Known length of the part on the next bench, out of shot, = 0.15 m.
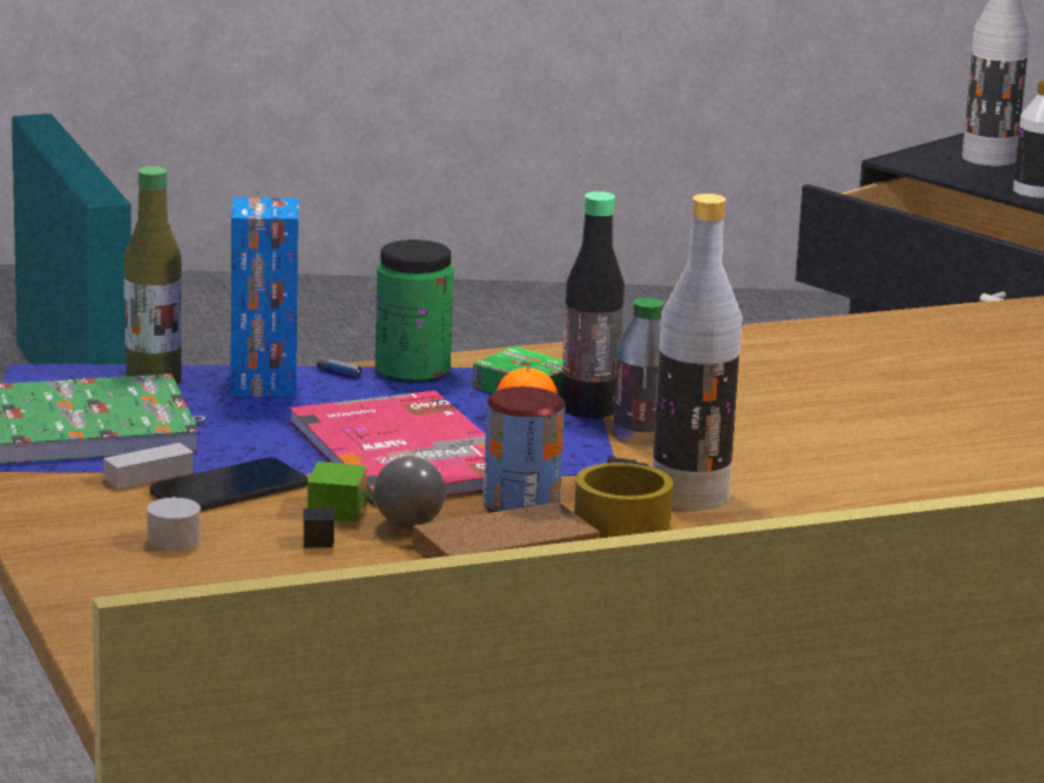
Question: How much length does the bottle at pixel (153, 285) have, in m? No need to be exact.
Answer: The longest visible dimension of the bottle at pixel (153, 285) is 0.2 m.

